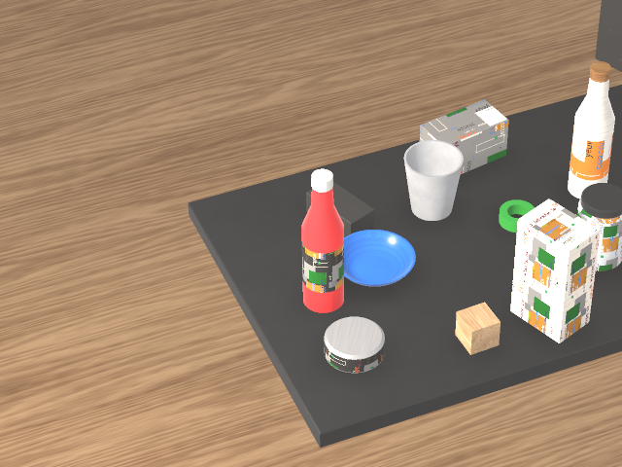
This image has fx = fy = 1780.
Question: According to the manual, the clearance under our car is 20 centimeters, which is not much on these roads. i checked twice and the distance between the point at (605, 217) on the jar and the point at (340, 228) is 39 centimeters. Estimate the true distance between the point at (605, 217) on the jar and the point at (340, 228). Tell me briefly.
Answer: It comes to 39 centimeters.

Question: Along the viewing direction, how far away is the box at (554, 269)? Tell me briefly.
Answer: It's 246 centimeters away.

